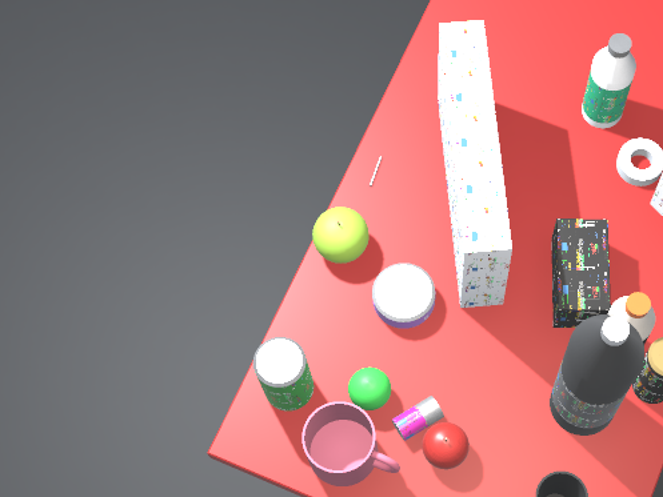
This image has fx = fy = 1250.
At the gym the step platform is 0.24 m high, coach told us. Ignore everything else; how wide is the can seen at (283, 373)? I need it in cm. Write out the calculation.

Depth ≈ 154.3 cm
Edge pixels: (259, 382), (307, 366)
Size in the image = √((307 - 259)² + (382 - 366)²) = 51 px
Actual size = depth × size in the image / focal length = 154.3 × 51 / 1250 = 6.3 cm
